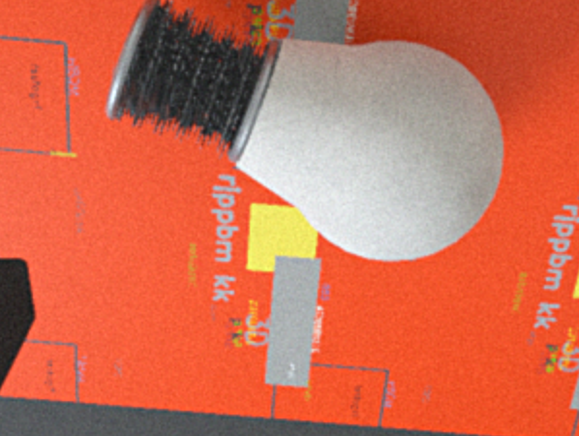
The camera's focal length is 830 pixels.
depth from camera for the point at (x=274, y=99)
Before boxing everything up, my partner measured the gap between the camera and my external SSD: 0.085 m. The camera is separated from the point at (x=274, y=99) by 0.144 m.
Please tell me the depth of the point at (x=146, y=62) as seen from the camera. Along the camera's viewing axis, the point at (x=146, y=62) is 0.144 m out.
